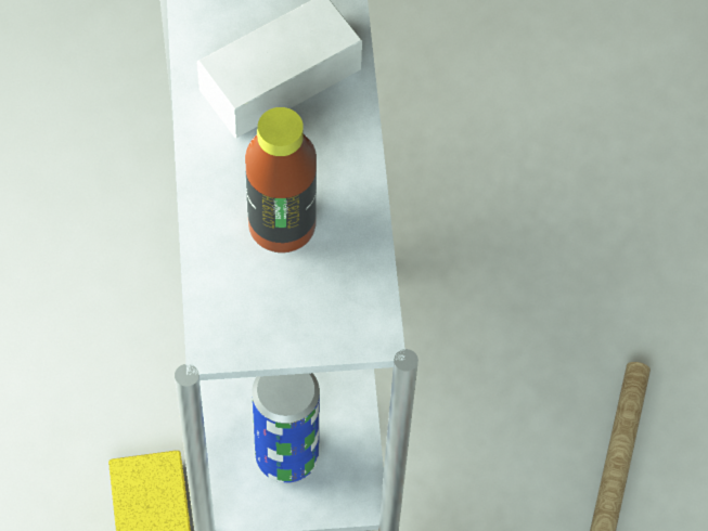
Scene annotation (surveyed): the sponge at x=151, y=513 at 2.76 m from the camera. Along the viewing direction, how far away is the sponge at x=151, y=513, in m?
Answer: 2.76 m.
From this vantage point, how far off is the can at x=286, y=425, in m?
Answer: 2.21 m.
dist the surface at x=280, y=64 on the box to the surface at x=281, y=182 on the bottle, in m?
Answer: 0.19 m.
